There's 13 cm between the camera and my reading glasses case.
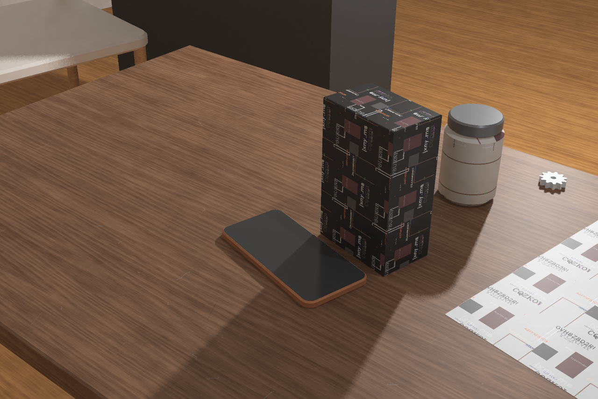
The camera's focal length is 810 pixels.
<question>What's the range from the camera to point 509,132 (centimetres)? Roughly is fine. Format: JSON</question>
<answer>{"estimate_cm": 246}</answer>
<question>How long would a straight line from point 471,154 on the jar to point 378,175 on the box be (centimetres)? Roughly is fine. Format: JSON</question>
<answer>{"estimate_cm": 17}</answer>
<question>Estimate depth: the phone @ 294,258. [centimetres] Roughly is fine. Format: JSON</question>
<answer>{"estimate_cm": 82}</answer>
